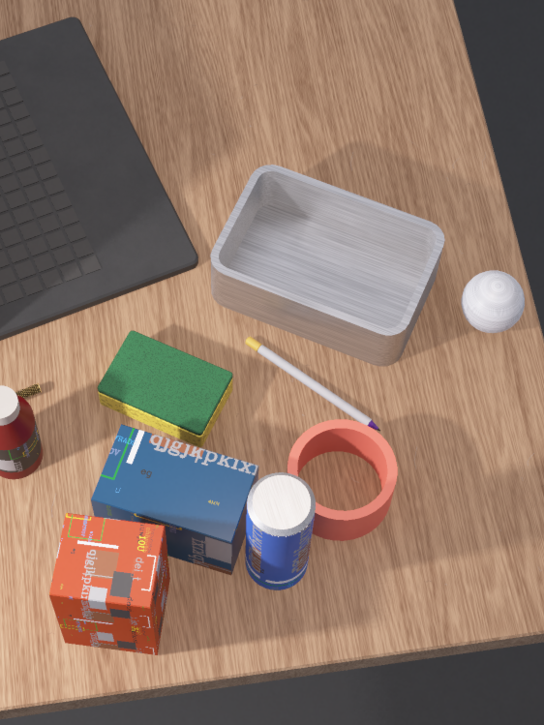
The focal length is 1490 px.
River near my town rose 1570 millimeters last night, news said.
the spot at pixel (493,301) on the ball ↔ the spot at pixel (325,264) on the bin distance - 167 millimeters
